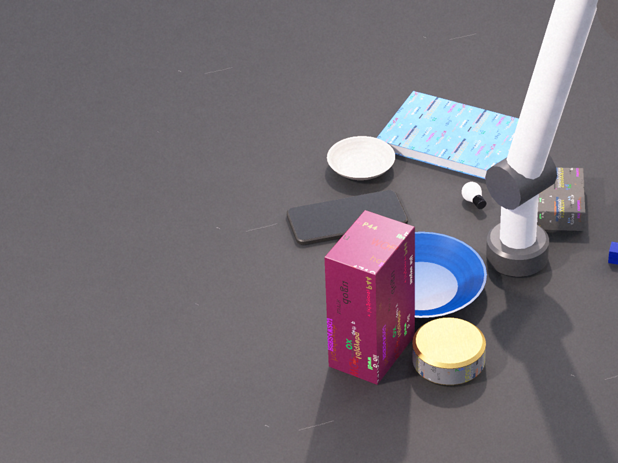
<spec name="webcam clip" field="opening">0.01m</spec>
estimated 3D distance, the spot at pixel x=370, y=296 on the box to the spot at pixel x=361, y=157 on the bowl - 0.44m.
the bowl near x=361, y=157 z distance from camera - 2.45m.
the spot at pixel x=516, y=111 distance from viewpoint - 2.52m.
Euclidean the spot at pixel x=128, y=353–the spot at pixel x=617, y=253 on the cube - 0.61m.
